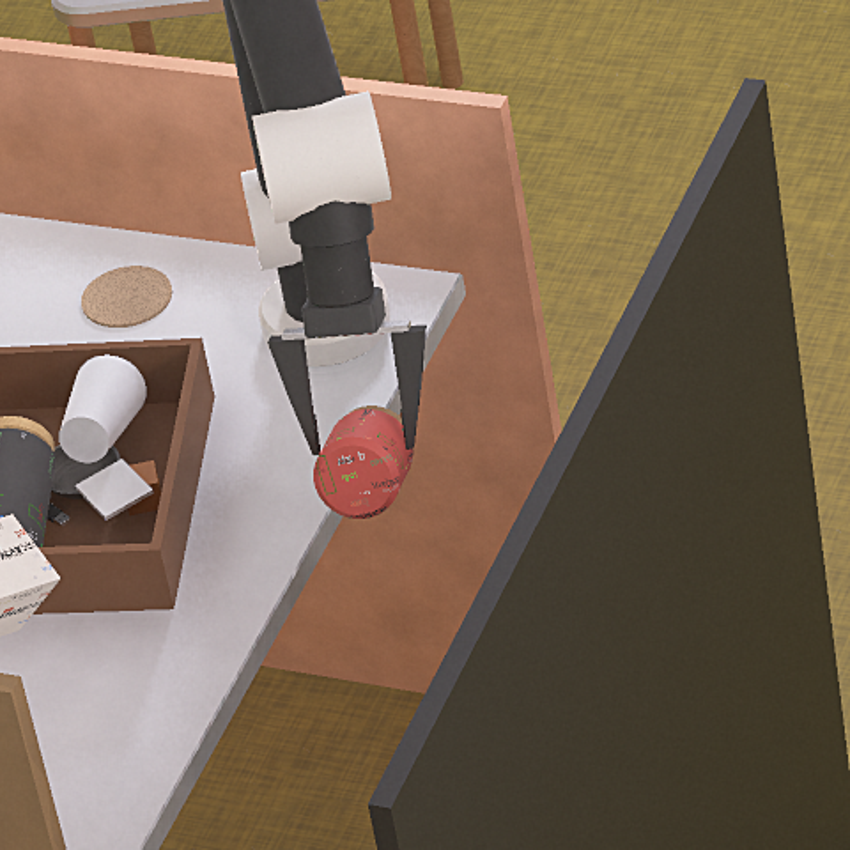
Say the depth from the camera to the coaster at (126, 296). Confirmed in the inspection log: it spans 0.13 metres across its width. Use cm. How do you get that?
True span: about 13.0 cm (given)
Edge pixels: (82, 296), (170, 296)
Span in the image = 170 - 82 = 88 px
Focal length: about 5070 px
Depth = focal length * true span / span in the image = 5070 * 13.0 / 88 = 749.0 cm
